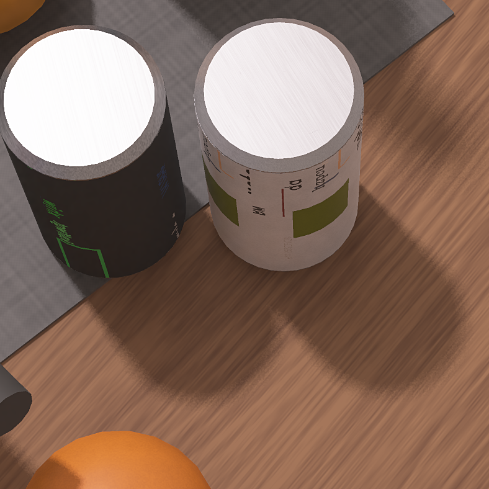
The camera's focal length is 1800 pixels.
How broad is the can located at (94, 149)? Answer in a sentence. I'd put it at 6.4 centimetres.
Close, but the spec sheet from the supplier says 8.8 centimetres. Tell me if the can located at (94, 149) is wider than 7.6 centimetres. Yes.
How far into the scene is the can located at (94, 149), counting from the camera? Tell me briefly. 94.2 centimetres.
